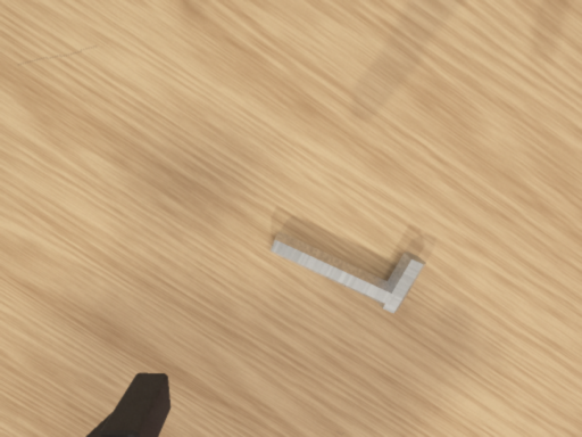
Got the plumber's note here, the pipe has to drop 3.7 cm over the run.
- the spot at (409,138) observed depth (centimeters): 12.8
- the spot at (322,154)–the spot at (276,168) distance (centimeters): 1.6
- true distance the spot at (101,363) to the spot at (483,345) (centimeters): 15.1
